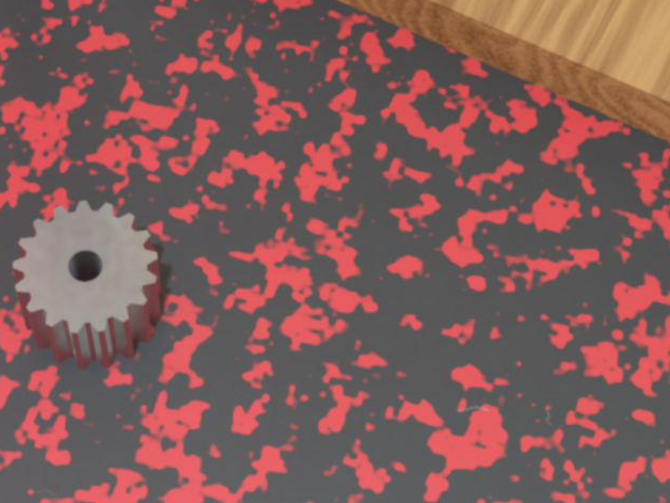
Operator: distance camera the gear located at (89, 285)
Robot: 43.7 centimeters
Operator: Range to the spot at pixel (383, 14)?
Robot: 48.6 centimeters
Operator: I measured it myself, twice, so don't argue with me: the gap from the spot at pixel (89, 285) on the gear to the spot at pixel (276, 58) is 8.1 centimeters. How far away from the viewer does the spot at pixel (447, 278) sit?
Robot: 48.8 centimeters
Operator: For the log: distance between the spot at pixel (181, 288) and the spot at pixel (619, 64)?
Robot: 11 centimeters
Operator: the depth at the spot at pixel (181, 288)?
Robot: 48.5 centimeters
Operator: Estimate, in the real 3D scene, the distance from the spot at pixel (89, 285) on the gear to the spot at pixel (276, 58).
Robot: 8.1 centimeters
